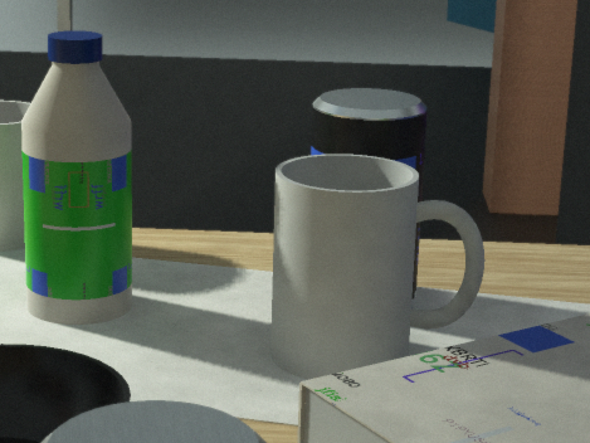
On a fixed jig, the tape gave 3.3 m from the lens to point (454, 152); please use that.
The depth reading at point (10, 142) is 0.719 m.
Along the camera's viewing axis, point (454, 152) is 3.3 m out.
